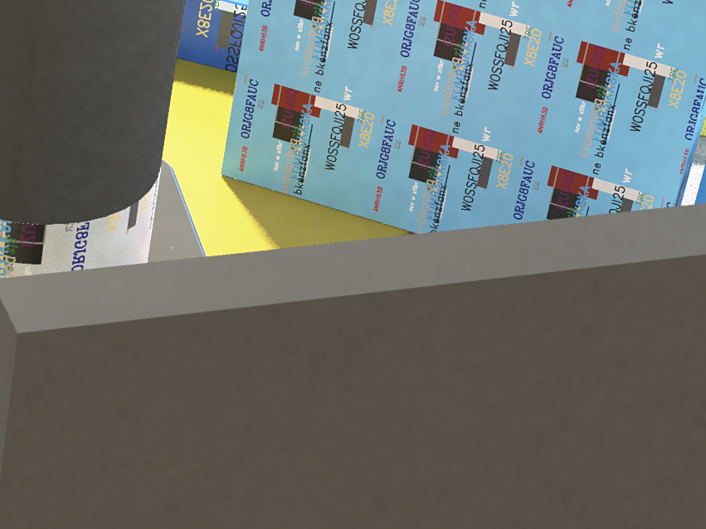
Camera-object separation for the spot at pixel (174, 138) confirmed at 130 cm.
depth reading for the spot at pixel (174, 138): 130 cm
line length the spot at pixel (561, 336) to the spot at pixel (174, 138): 60 cm
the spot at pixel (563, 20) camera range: 119.5 cm
